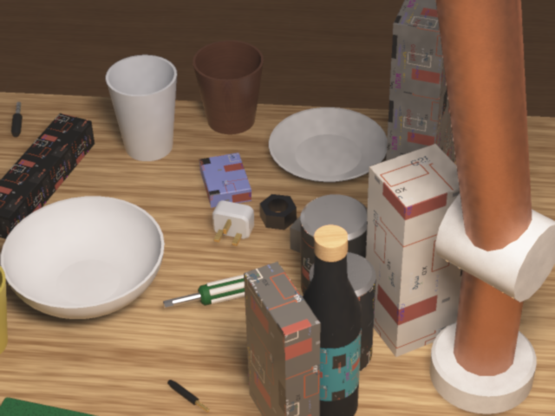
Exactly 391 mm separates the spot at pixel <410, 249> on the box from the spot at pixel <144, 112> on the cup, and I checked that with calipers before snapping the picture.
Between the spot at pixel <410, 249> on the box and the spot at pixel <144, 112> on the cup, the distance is 391 mm.
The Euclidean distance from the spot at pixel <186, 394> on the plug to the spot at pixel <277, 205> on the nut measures 270 mm.
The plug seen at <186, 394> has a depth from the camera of 1138 mm.
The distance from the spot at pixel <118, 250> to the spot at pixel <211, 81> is 226 mm.
